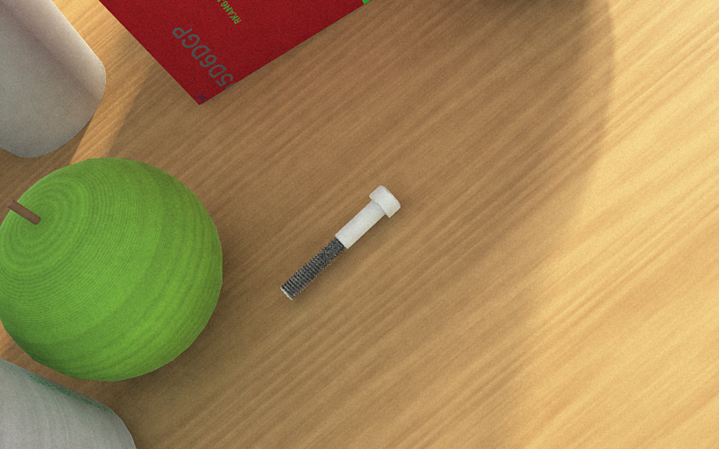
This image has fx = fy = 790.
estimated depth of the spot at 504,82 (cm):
25.2
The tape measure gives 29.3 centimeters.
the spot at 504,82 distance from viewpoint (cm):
29.3
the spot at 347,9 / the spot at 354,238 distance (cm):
11.6
